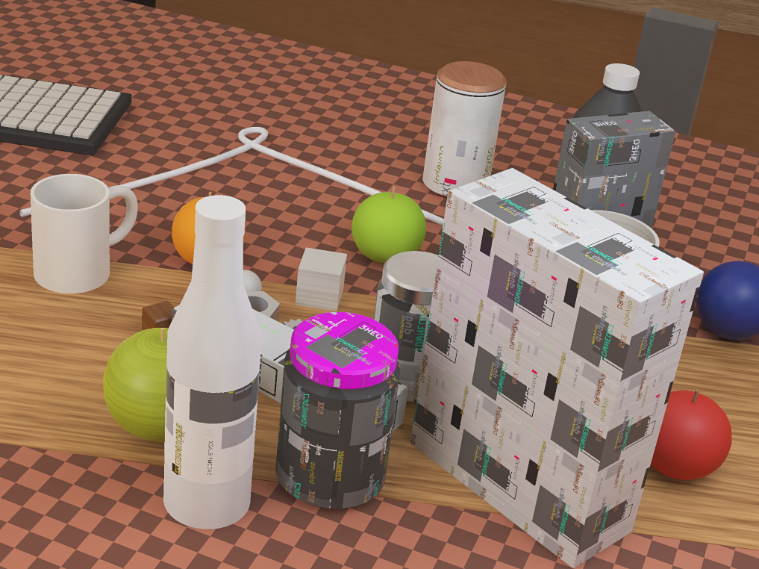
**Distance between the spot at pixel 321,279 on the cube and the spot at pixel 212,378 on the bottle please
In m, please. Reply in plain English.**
Around 0.305 m.

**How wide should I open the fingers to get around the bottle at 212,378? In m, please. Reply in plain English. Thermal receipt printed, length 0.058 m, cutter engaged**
I'd say 0.058 m.

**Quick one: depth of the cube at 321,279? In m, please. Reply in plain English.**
It's 1.121 m away.

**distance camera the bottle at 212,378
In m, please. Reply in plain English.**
The camera is 0.832 m from the bottle at 212,378.

